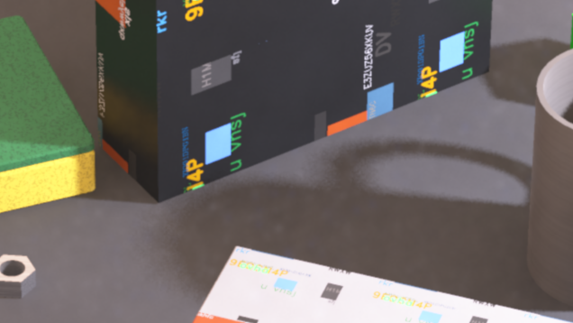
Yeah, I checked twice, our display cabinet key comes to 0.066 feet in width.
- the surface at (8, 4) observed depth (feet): 7.4
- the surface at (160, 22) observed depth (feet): 6.8
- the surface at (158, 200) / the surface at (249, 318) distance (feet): 0.7
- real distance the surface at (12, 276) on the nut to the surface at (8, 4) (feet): 0.7
